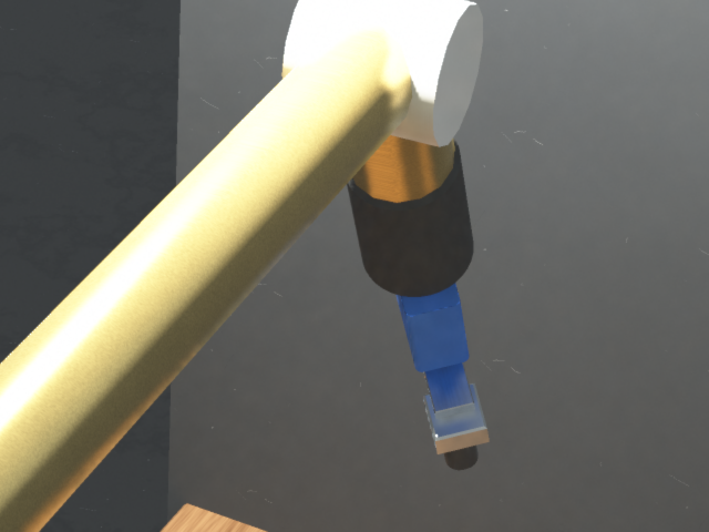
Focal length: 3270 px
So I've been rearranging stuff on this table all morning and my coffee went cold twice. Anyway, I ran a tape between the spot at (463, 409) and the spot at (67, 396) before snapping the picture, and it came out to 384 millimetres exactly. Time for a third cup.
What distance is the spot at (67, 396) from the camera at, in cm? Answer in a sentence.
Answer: Measured from the camera, the spot at (67, 396) is 88.3 cm away.
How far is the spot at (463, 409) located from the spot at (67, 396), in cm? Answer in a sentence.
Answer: The segment joining the spot at (463, 409) and the spot at (67, 396) has a length of 38.4 cm.
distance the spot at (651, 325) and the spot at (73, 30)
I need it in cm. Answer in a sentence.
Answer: Going straight from the spot at (651, 325) to the spot at (73, 30) covers 173.5 cm.
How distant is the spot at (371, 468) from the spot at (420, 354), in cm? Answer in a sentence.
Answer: The direct distance between the spot at (420, 354) and the spot at (371, 468) works out to 28.1 cm.
